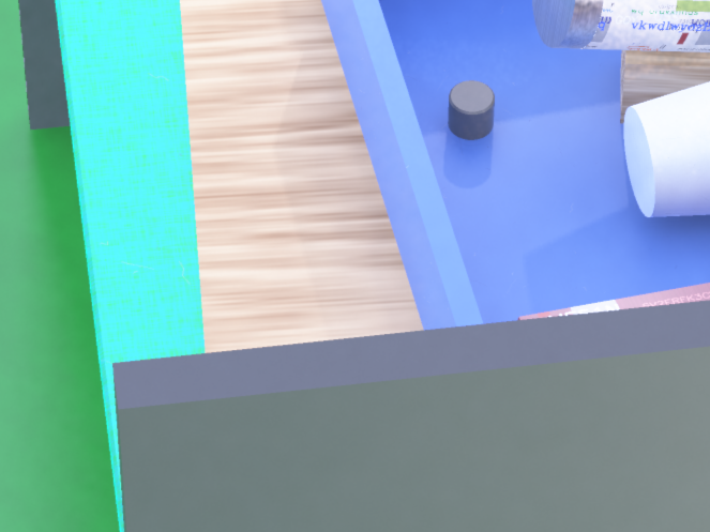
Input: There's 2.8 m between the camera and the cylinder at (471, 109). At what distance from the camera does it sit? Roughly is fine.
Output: 2.8 m from the camera.
